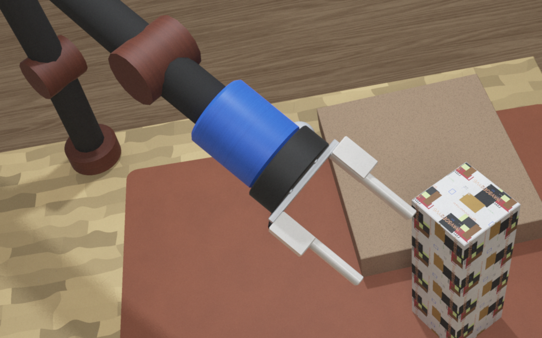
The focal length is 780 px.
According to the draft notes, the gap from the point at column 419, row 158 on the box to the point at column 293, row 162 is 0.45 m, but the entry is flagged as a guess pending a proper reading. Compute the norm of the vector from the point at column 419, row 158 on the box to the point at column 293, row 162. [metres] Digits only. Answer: 0.369
